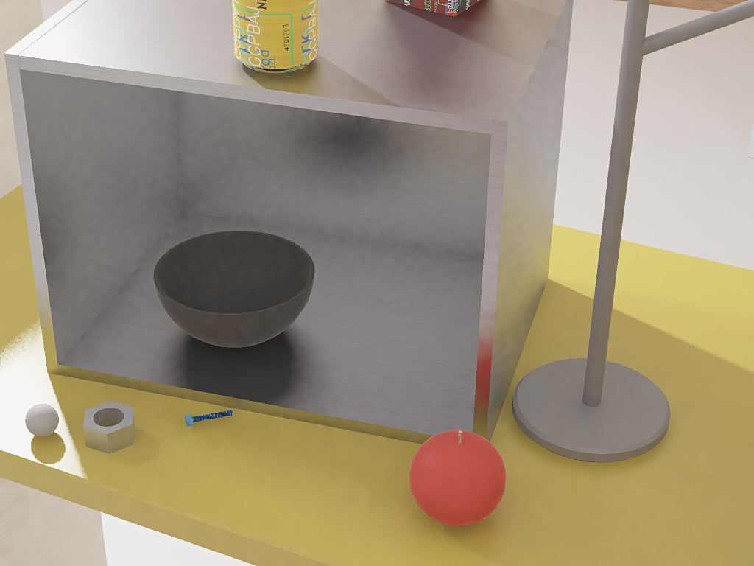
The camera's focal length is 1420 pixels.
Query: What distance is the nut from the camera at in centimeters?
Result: 113.8 centimeters.
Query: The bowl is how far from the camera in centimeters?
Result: 130.9 centimeters.
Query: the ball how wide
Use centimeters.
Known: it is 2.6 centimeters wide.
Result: 2.6 centimeters.
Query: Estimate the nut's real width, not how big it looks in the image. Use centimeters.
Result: 3.9 centimeters.
